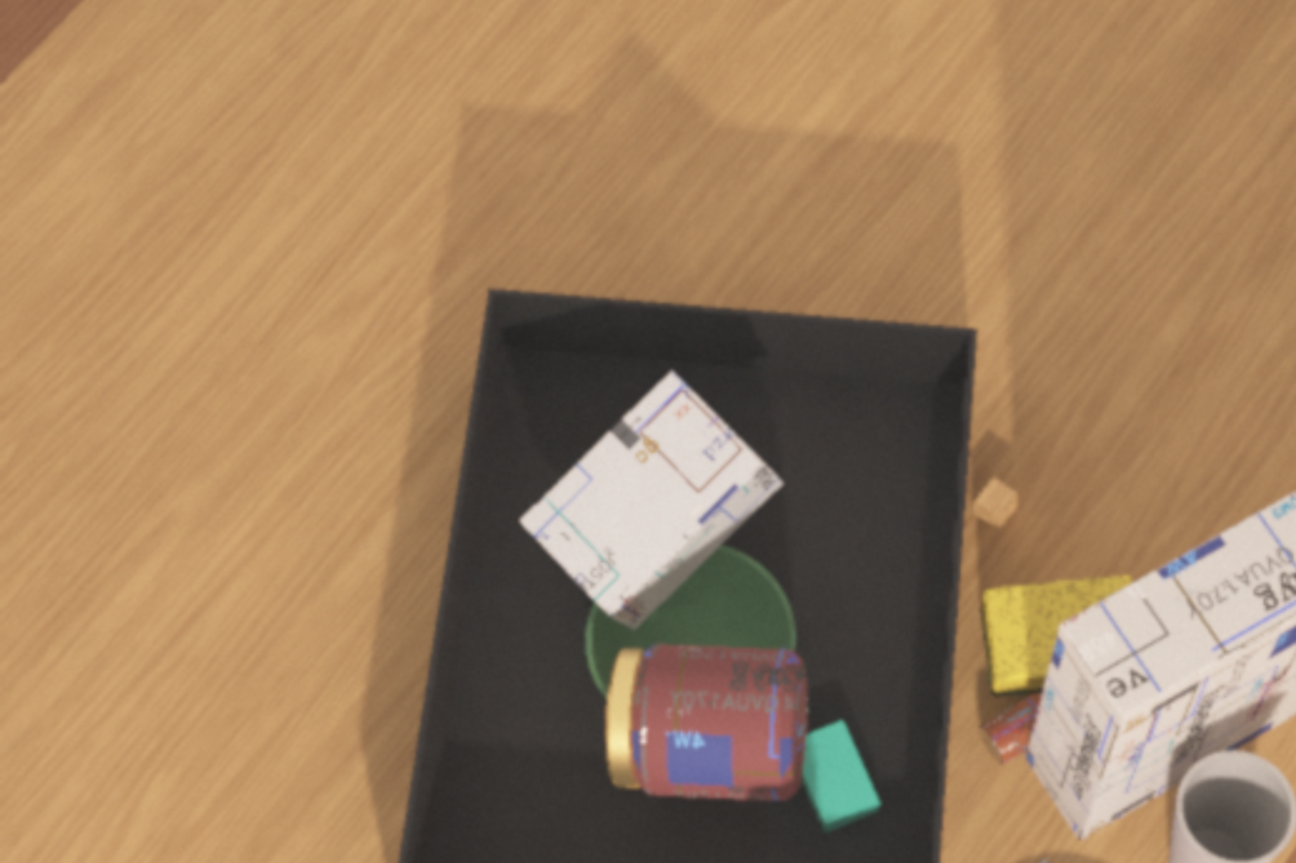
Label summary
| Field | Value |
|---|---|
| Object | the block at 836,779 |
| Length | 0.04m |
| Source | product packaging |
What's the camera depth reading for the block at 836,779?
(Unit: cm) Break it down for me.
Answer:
True size = 4.0 cm, as given
Endpoints: (815, 734), (852, 819)
Size in the image = √((852 − 815)² + (819 − 734)²) = 93 px
Focal length ≈ 2710 px
Depth = focal length × true size / size in the image = 2710 × 4.0 / 93 = 116.6 cm
